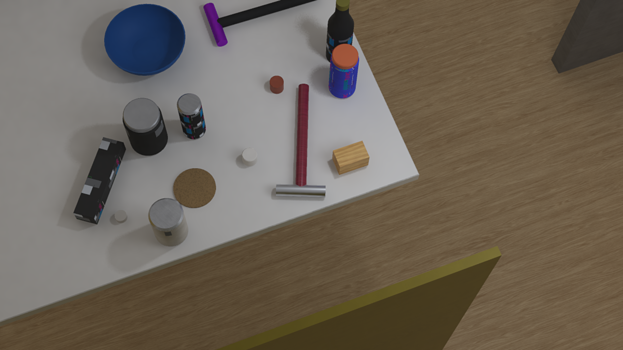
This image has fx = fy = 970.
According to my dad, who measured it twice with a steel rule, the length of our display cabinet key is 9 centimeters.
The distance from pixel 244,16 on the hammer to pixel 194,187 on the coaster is 45 centimeters.
